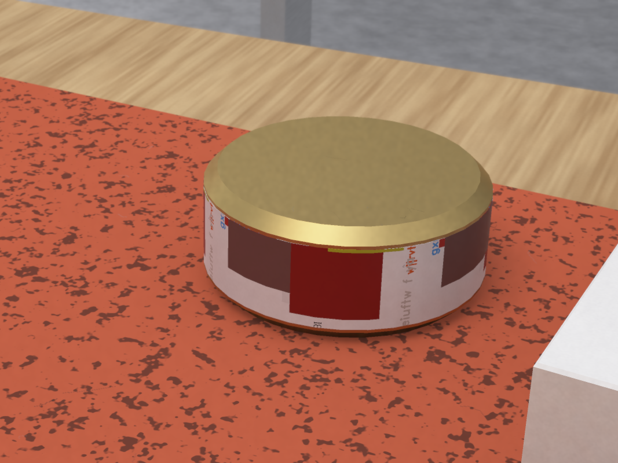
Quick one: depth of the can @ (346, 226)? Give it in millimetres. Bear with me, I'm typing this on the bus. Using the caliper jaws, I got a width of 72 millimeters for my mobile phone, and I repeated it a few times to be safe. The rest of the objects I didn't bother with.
366
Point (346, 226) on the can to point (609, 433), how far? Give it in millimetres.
106
